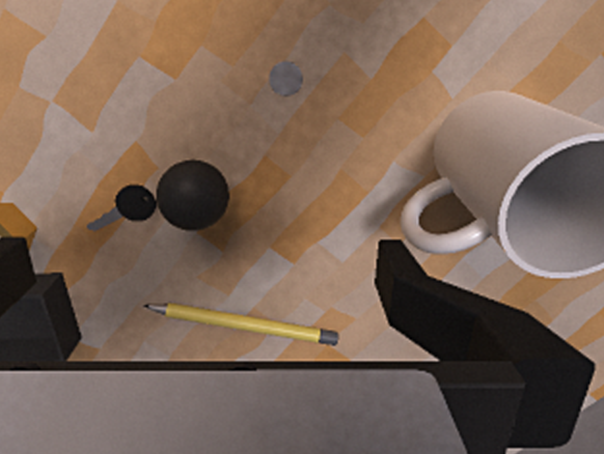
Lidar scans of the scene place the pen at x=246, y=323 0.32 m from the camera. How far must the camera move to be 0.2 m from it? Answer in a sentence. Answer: That comes to 0.12 m.
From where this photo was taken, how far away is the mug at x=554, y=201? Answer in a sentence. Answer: It's 0.237 m away.
